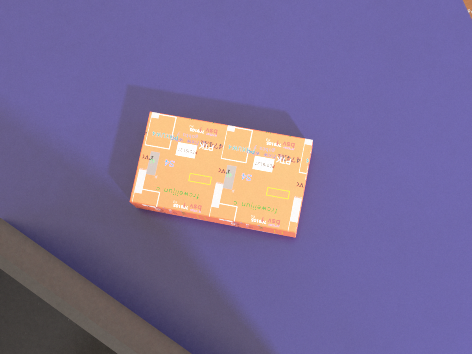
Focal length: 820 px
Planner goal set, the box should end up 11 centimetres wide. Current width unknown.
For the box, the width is 8 centimetres.
